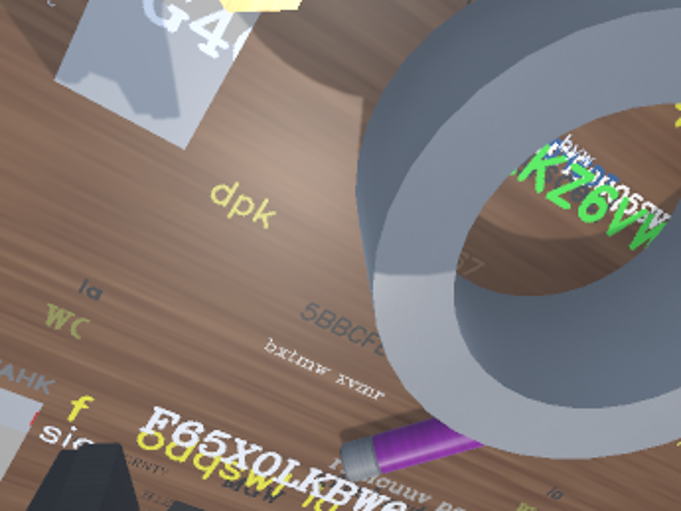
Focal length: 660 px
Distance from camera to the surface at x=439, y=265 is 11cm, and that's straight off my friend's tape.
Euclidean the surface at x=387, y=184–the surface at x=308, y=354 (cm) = 7
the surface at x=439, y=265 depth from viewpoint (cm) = 11
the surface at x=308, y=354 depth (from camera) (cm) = 16.7
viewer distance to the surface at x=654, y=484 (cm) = 20
